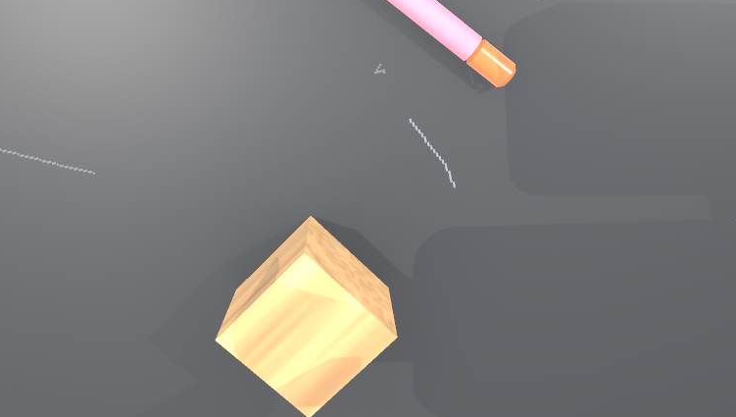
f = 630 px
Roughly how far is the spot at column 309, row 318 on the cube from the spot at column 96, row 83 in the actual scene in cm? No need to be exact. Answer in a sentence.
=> A string stretched from the spot at column 309, row 318 on the cube to the spot at column 96, row 83 would measure 8 cm.
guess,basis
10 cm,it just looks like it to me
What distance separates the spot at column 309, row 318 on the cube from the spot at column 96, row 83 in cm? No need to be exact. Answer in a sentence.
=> Measured in 3D, the distance from the spot at column 309, row 318 on the cube to the spot at column 96, row 83 is 8 cm.
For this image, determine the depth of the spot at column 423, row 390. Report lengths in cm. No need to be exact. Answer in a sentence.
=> The camera is separated from the spot at column 423, row 390 by 19 cm.
